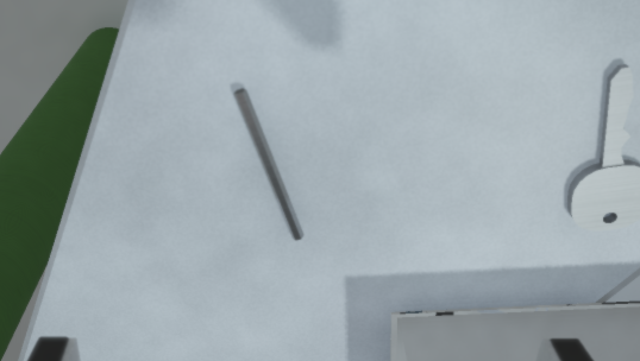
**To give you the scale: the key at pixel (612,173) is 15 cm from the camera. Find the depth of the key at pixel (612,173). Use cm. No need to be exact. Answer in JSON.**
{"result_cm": 15}

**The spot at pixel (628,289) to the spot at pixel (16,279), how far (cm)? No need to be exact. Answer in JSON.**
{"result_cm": 35}

